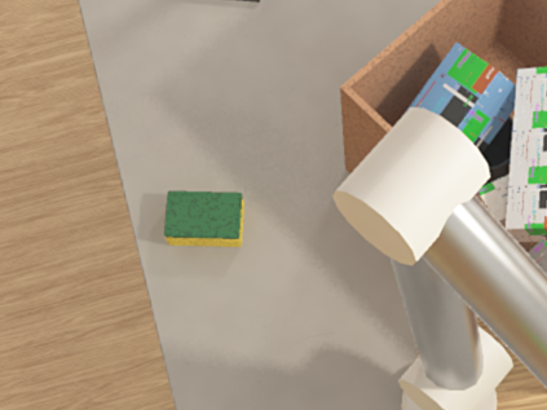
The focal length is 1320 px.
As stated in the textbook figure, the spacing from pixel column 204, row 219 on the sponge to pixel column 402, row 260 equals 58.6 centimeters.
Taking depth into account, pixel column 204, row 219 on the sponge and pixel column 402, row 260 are 58.6 centimeters apart.
